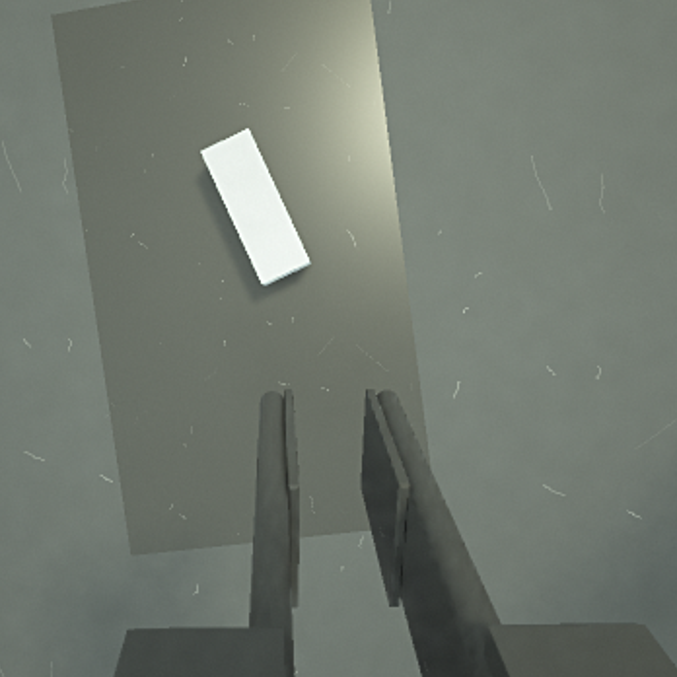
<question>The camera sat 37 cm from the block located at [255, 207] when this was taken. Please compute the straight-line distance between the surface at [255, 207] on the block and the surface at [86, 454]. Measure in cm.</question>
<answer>about 23.2 cm</answer>
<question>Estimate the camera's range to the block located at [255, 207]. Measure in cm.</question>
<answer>37 cm</answer>
